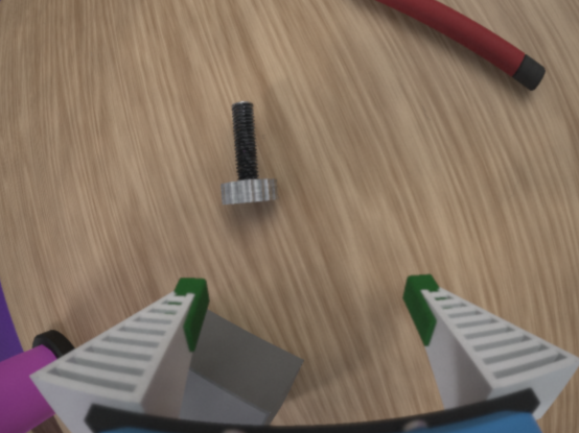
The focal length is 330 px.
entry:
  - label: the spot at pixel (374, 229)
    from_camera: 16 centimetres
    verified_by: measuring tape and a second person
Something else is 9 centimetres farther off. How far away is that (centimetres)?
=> That comes to 25 centimetres.
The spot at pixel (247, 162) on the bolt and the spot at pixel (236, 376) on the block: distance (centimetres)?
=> 10.4 centimetres
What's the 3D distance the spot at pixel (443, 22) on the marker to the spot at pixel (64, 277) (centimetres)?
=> It comes to 33.5 centimetres.
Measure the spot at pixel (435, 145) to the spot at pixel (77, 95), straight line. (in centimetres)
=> It comes to 26.8 centimetres.
